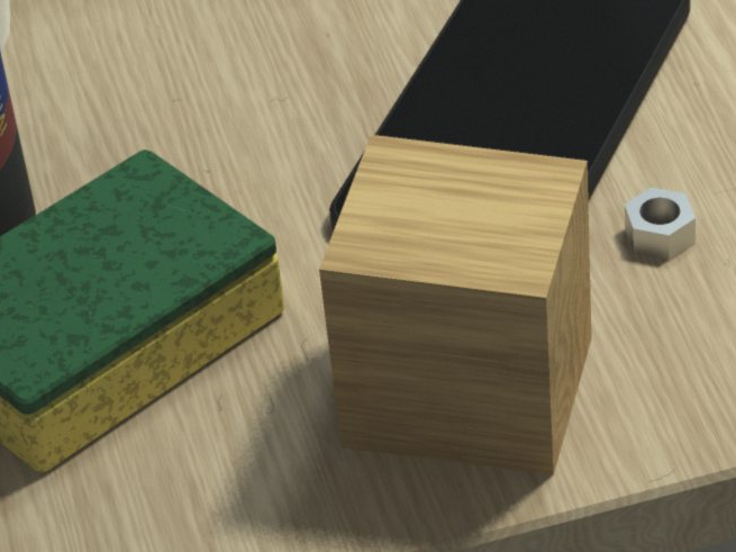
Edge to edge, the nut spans 21 millimetres.
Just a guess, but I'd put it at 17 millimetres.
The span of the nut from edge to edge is 21 millimetres.
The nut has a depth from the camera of 835 millimetres.
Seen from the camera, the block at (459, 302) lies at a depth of 723 millimetres.
